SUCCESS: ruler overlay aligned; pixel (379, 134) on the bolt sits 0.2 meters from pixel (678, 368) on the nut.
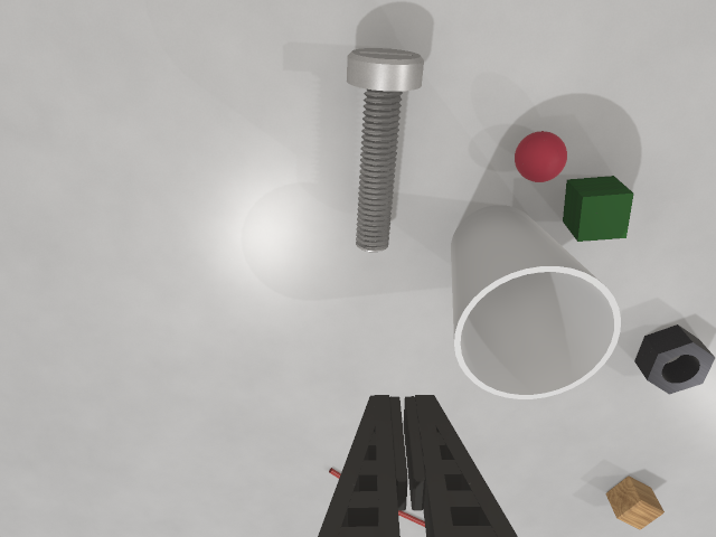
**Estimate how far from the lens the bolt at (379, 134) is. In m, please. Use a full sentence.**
In camera coordinates, the bolt at (379, 134) has a depth of 0.211 meters.

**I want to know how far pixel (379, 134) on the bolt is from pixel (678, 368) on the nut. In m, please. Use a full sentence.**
Taking depth into account, pixel (379, 134) on the bolt and pixel (678, 368) on the nut are 0.2 meters apart.

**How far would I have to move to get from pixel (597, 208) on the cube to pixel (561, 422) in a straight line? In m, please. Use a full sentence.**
Between pixel (597, 208) on the cube and pixel (561, 422), the distance is 0.141 meters.

